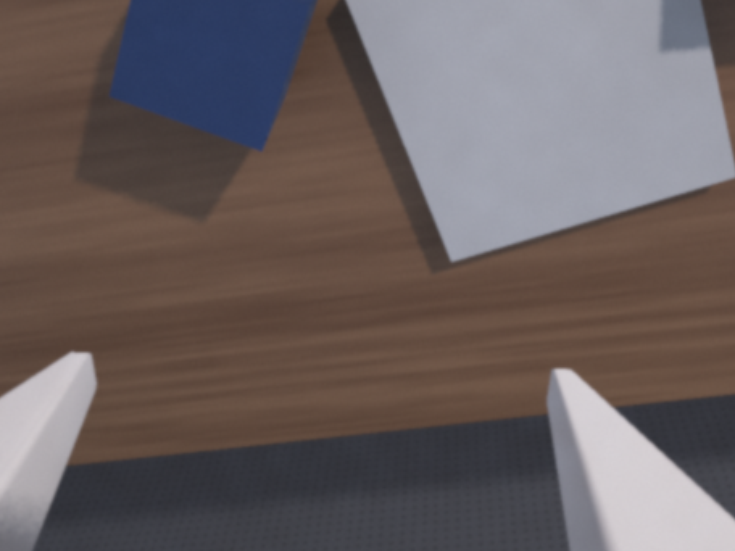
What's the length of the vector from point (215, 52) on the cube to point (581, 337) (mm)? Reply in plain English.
About 150 millimetres, straight-line.

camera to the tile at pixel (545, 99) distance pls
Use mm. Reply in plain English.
Roughly 241 millimetres.

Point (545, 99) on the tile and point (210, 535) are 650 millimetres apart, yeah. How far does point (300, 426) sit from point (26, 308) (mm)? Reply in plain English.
It comes to 100 millimetres.

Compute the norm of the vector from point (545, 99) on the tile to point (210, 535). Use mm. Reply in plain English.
Straight line: 650 millimetres.

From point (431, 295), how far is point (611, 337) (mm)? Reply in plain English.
61 millimetres

